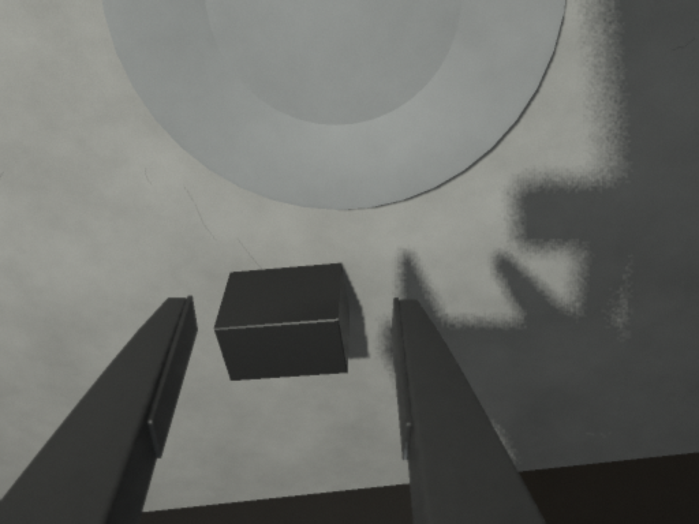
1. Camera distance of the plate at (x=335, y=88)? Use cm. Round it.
approx. 35 centimetres
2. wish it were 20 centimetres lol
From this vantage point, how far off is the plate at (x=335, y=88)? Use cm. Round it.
approx. 35 centimetres
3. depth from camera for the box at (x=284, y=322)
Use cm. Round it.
approx. 38 centimetres
